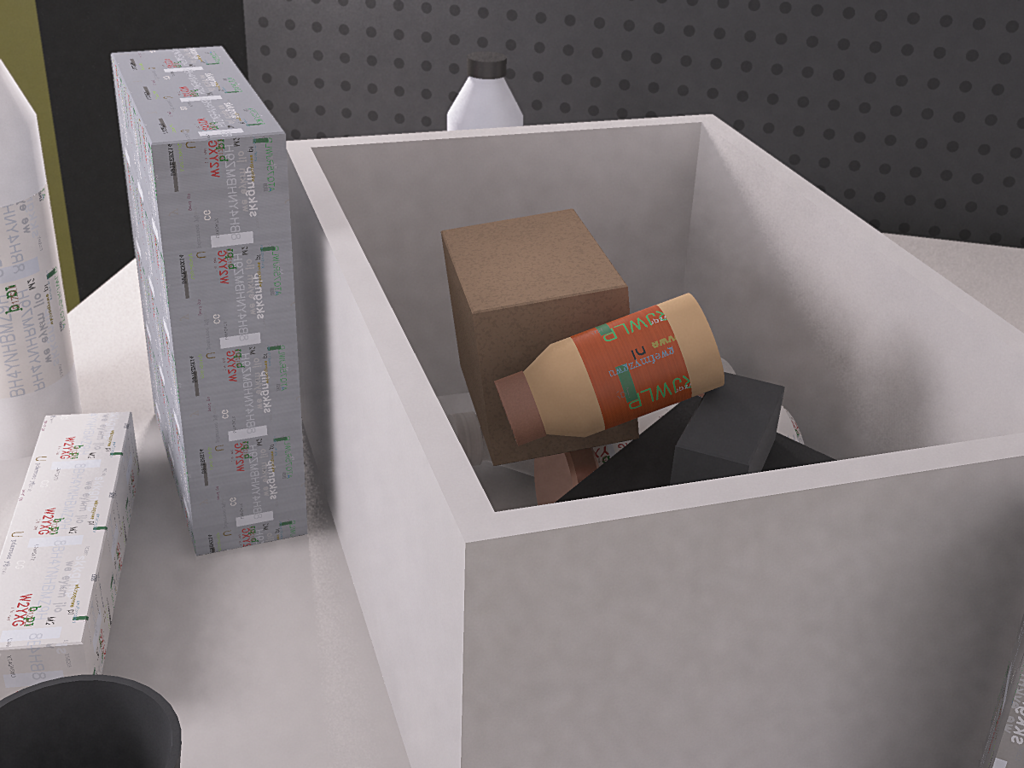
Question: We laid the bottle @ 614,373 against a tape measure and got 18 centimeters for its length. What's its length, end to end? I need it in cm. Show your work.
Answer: Actual size ≈ 18.0 cm (from the question)
There's nothing to calculate: the length is 18.0 cm.
